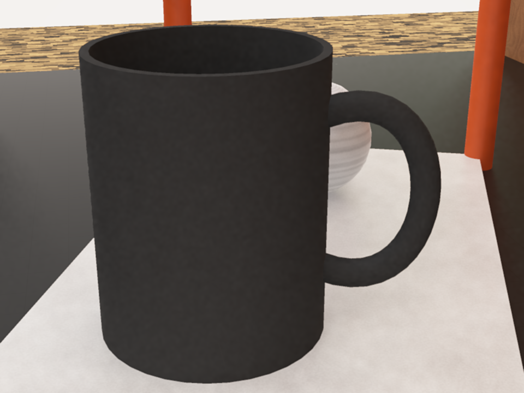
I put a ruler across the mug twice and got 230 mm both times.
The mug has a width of 230 mm.
